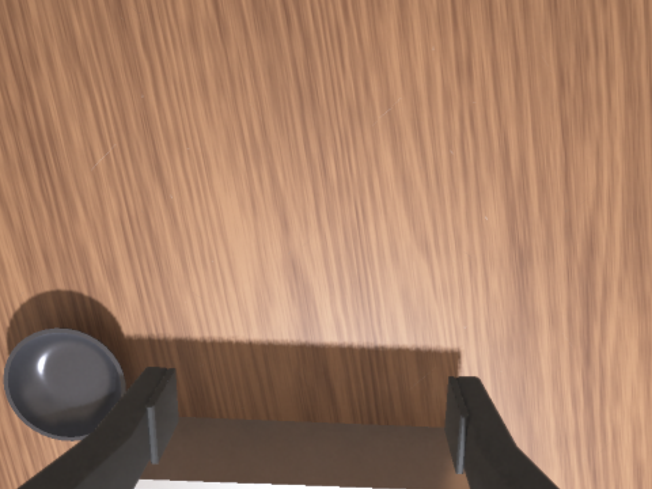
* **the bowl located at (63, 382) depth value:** 42.5 cm
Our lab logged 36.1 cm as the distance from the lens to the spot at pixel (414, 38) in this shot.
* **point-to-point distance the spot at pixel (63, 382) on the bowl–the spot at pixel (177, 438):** 8.9 cm
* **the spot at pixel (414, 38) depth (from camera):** 36.1 cm
